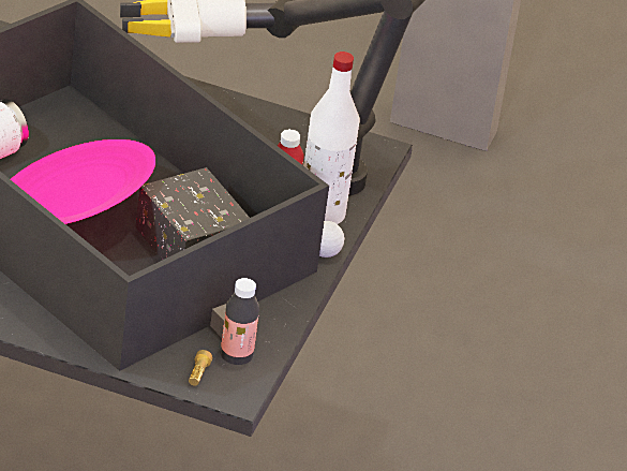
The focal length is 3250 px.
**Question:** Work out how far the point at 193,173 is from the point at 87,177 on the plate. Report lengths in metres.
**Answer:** approximately 0.17 meters

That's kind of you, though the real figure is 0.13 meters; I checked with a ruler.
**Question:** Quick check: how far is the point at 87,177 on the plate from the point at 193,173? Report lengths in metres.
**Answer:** 0.13 meters

